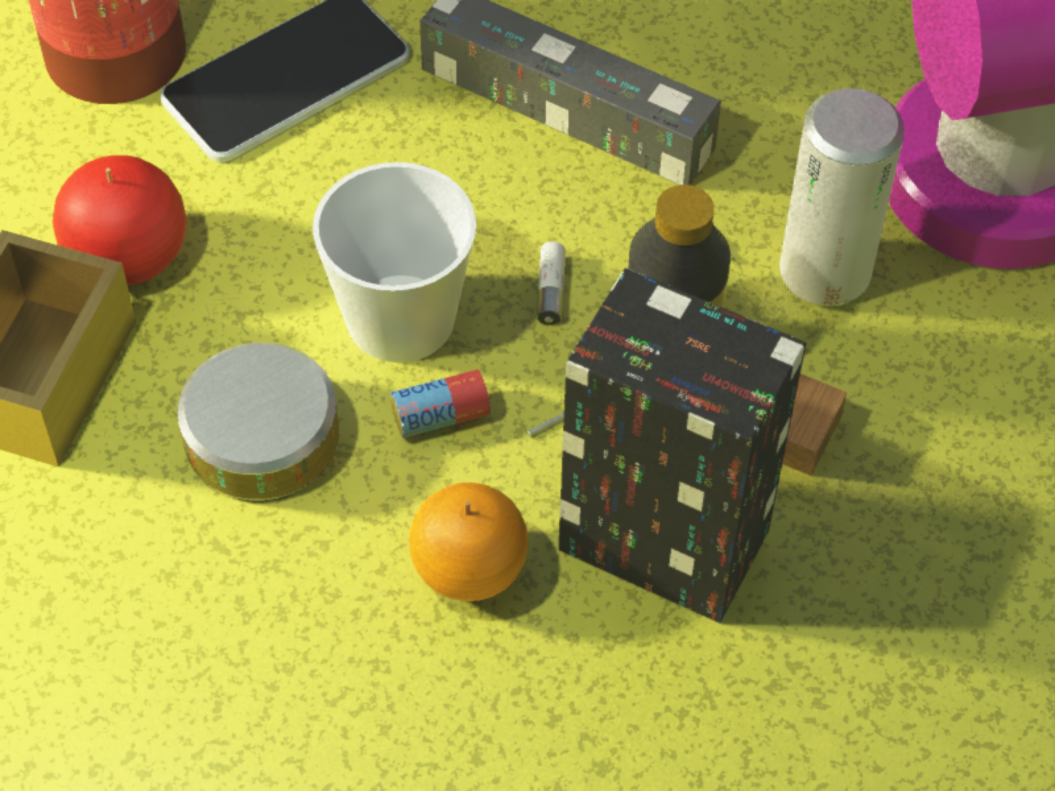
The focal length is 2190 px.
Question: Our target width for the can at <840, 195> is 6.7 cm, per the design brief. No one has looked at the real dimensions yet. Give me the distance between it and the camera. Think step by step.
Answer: Physical size ≈ 5.1 cm
Opposite edges: (793, 187), (886, 206)
Size in the image = √((886 - 793)² + (206 - 187)²) = 95 px
Depth = focal length · physical size / size in the image = 2190 · 5.1 / 95 = 117.6 cm
